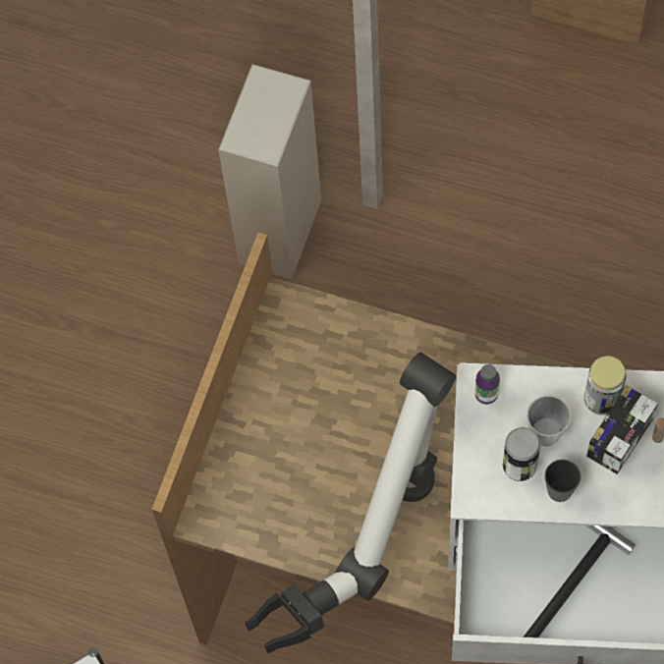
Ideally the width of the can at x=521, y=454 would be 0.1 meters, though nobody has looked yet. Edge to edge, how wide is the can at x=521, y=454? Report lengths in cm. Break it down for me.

Depth ≈ 393.7 cm
Endpoints: (503, 452), (539, 456)
Apparent size = √((539 - 503)² + (456 - 452)²) = 36 px
Focal length ≈ 2120 px
Physical size = depth · apparent size / focal length = 393.7 · 36 / 2120 = 6.7 cm
